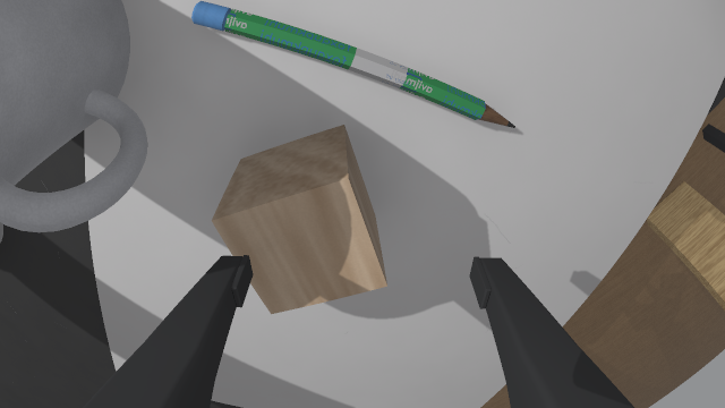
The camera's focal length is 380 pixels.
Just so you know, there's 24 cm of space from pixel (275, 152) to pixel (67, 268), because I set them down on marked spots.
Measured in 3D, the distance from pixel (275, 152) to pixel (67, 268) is 24 cm.
